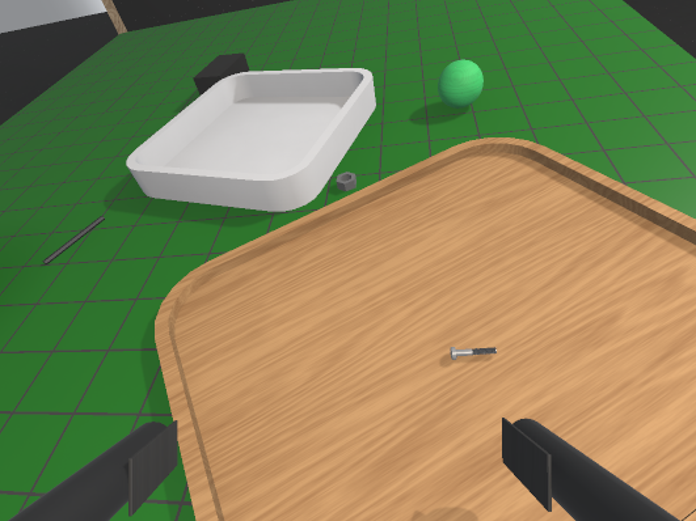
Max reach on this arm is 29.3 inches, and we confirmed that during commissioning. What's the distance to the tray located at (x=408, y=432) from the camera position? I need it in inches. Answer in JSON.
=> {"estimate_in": 6.4}
